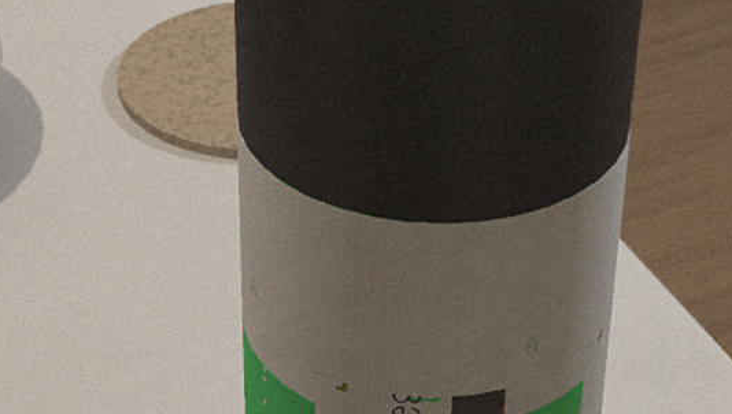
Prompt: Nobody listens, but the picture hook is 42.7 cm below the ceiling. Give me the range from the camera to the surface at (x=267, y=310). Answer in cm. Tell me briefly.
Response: Its depth is about 39.2 cm.

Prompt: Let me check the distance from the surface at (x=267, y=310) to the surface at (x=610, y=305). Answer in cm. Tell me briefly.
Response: About 6.9 cm apart.

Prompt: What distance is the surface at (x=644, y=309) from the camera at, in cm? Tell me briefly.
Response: Looks like 58.7 cm.

